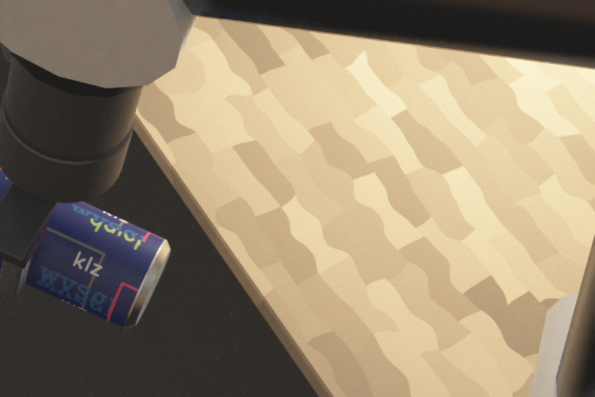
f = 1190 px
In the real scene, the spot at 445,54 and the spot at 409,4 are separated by 59.8 centimetres, point to point.
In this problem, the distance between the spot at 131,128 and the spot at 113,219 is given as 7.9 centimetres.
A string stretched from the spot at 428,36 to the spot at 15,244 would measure 22.8 centimetres.
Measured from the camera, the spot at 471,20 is 34.3 centimetres away.
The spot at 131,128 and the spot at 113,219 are 7.9 centimetres apart.
